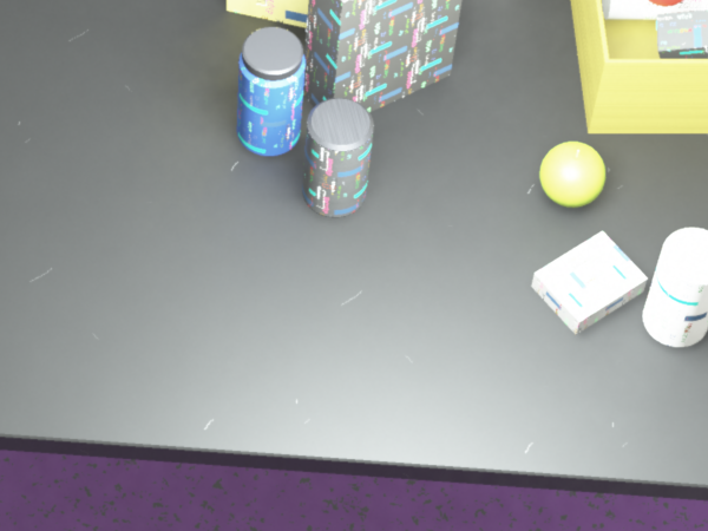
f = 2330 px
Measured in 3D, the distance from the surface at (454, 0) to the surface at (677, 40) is 0.8 feet.
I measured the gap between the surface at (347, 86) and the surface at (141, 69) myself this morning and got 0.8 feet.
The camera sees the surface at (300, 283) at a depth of 8 feet.
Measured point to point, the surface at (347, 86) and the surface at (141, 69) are 0.8 feet apart.
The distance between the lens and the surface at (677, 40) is 8.3 feet.
